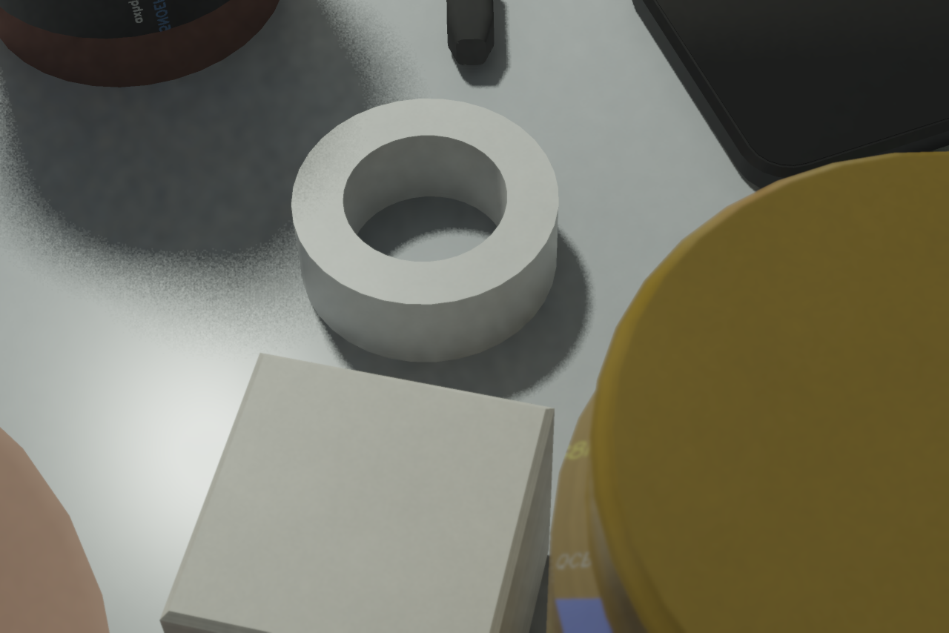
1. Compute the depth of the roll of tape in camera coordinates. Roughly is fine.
0.35m
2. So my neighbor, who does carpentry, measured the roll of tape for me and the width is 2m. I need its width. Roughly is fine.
It looks closer to 0.05m, so I'd double-check that 2m.
